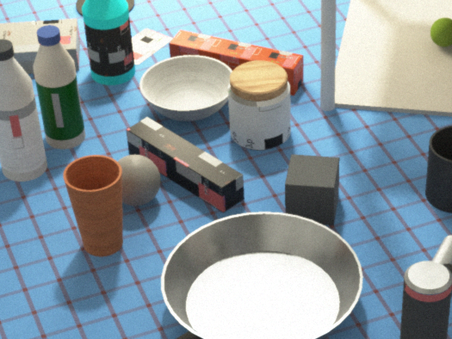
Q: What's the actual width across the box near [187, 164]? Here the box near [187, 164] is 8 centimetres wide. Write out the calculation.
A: True size = 8.0 cm (from the question)
There's nothing to calculate: the width is 8.0 cm.
